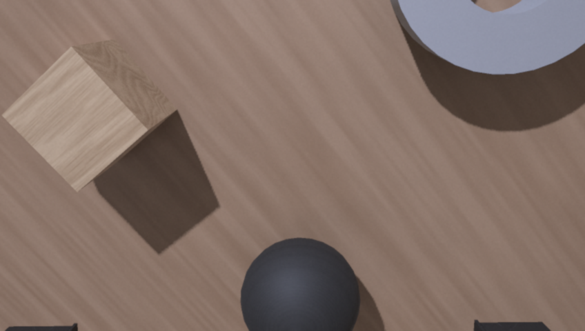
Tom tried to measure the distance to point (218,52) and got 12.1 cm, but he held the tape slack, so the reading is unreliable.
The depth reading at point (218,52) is 17 cm.
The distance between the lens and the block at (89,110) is 14.7 cm.
